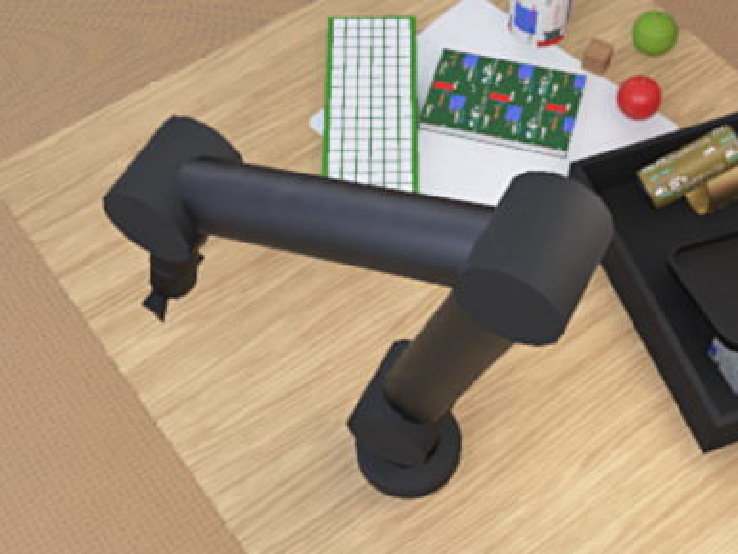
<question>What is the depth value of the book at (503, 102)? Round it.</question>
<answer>157 cm</answer>
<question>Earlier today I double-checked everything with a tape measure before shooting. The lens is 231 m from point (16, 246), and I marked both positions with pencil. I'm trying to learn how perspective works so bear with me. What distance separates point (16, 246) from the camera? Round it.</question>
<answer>Roughly 231 cm. The 231 m figure must have the wrong number or unit.</answer>
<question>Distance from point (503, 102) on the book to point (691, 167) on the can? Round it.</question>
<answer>31 cm</answer>
